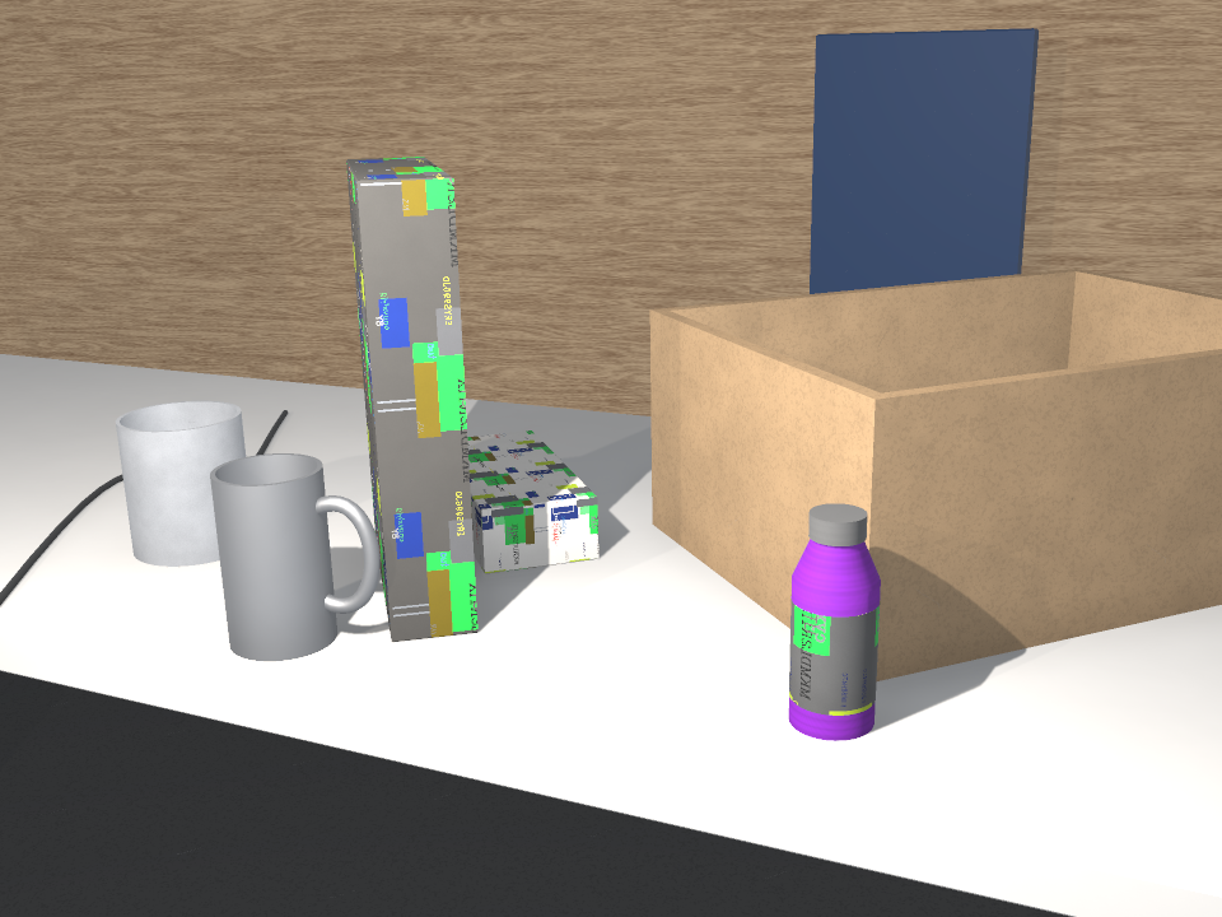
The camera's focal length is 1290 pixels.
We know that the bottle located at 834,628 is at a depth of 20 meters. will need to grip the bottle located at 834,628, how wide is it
0.05 meters

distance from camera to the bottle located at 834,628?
Roughly 0.67 meters. The 20 meters figure must have the wrong number or unit.

